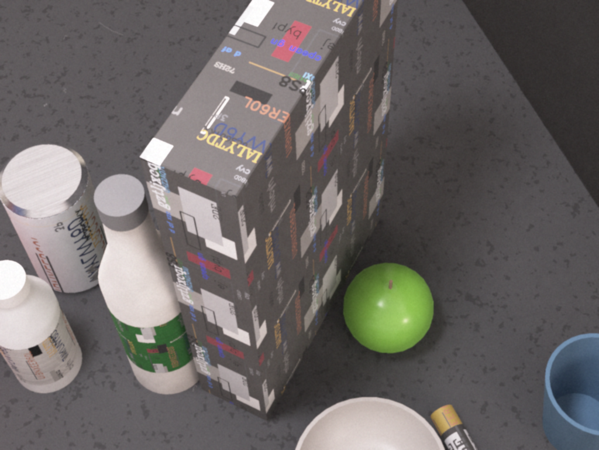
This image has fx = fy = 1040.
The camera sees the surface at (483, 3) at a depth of 1208 mm.
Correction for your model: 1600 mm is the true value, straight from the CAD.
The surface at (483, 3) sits 1600 mm from the camera.
